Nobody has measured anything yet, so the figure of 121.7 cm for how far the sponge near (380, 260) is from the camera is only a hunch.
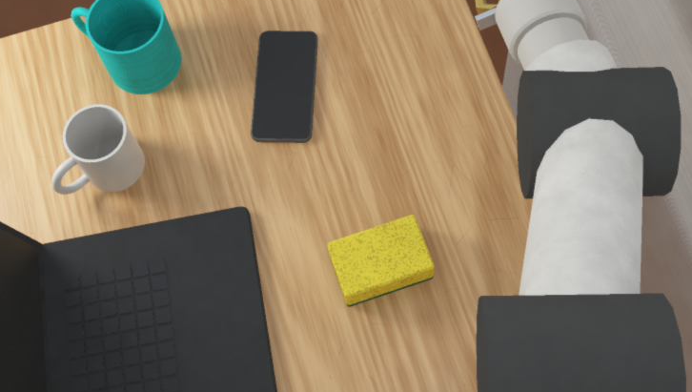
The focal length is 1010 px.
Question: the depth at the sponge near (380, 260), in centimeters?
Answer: Its depth is about 105.6 cm.

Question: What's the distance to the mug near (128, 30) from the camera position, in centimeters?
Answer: It's roughly 121.5 cm from the lens.

